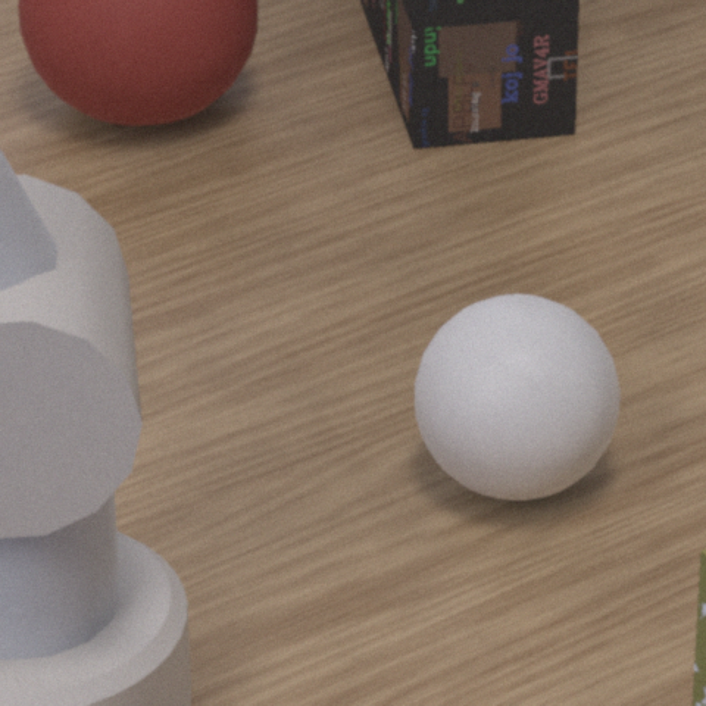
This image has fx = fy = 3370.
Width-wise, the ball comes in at 55 millimeters.
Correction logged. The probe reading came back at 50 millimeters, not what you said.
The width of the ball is 50 millimeters.
